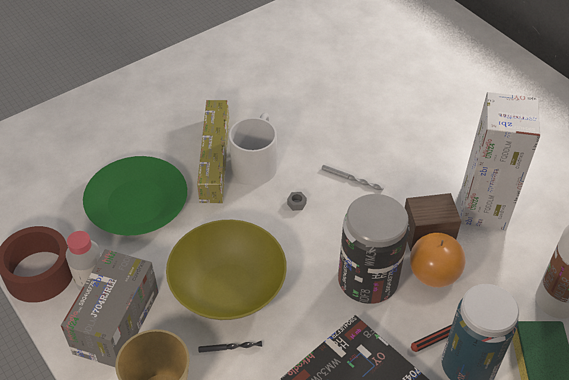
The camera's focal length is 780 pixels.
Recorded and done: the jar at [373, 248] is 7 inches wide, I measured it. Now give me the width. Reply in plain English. 7 inches wide.
